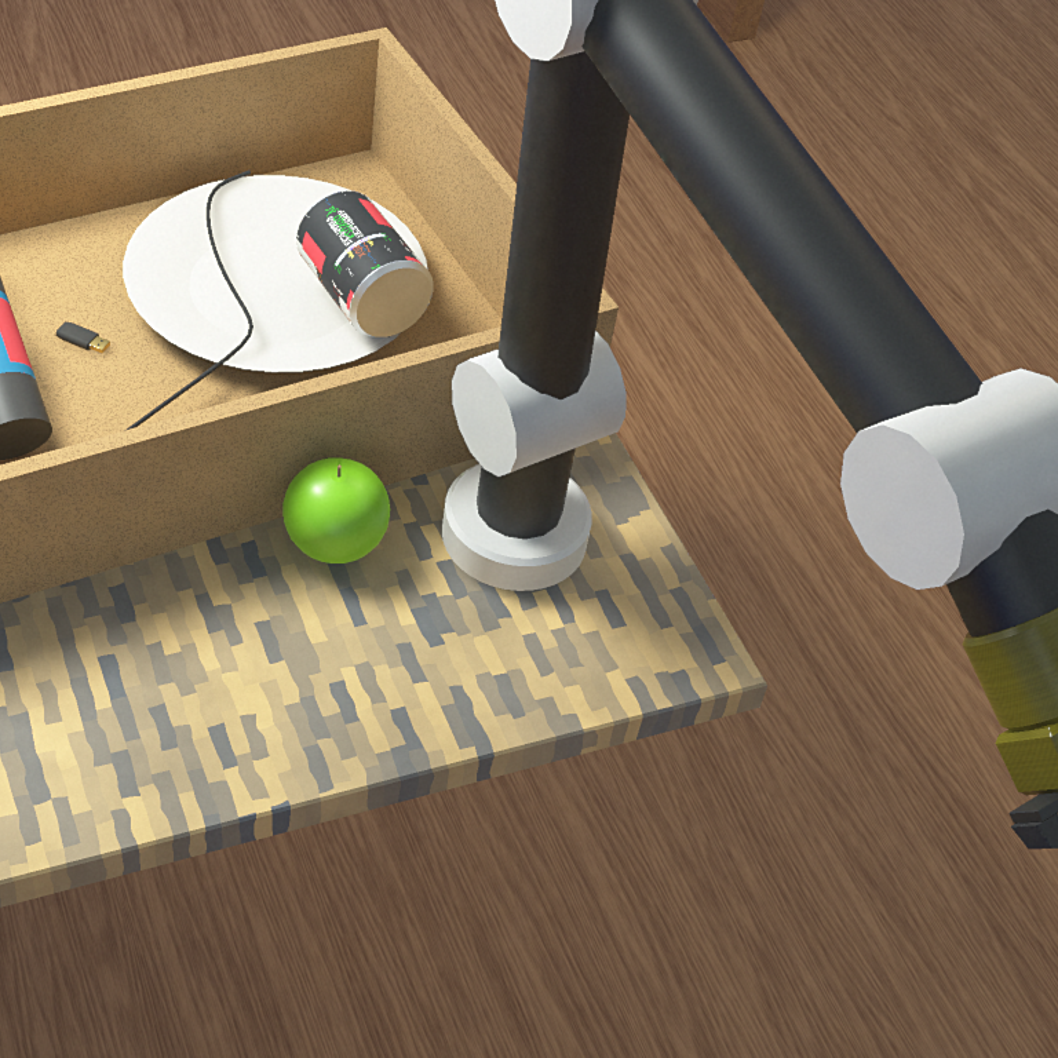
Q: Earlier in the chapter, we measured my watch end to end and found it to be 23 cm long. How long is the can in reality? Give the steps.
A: Depth ≈ 145.8 cm
Opposite edges: (315, 204), (411, 324)
Span in the image = √((411 − 315)² + (324 − 204)²) = 154 px
Focal length ≈ 1820 px
Physical span = depth × span in the image ÷ focal length = 145.8 × 154 ÷ 1820 = 12.3 cm
